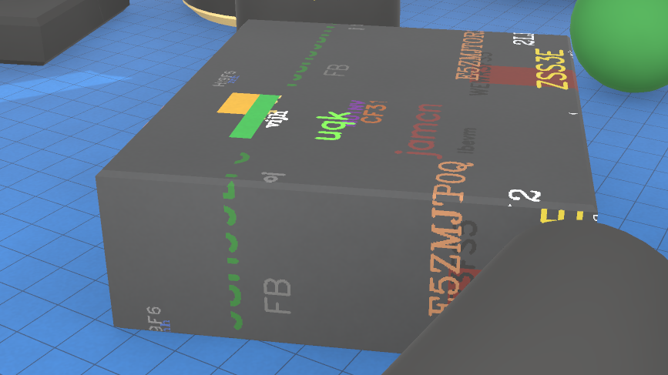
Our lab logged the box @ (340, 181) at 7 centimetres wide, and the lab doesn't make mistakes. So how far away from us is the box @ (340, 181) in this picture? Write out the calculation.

Actual span = 7.0 cm (as stated)
Endpoints: (96, 174), (596, 200)
Apparent span = √((596 - 96)² + (200 - 174)²) = 501 px
Focal length ≈ 900 px
Distance from the camera = focal length × actual span / apparent span = 900 × 7.0 / 501 = 12.6 cm
